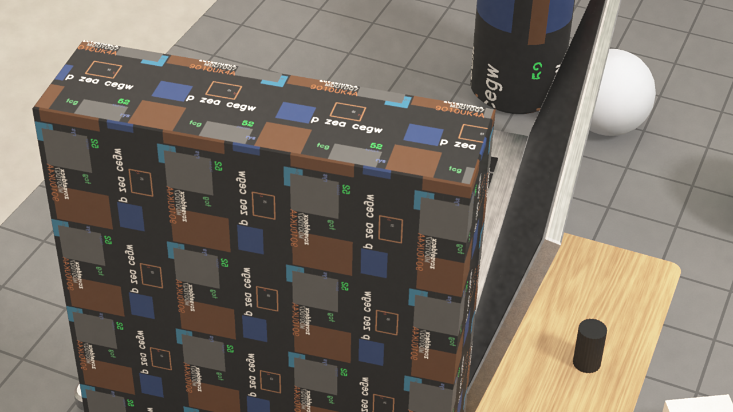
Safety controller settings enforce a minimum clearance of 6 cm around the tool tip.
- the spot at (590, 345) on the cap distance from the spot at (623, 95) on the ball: 23 cm.
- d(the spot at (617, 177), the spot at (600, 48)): 26 cm.
